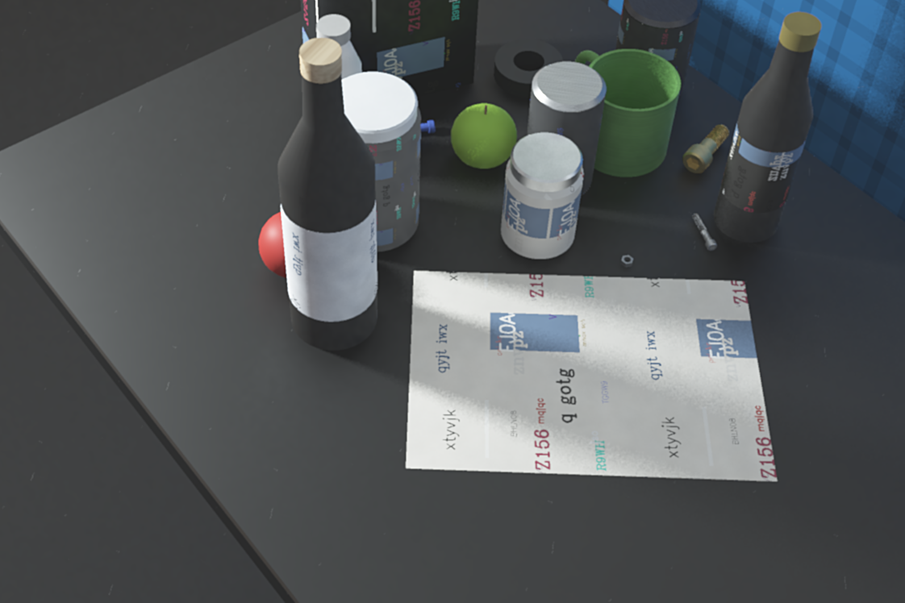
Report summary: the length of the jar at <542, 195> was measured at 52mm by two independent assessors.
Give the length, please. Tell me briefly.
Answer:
52mm, as you mentioned.
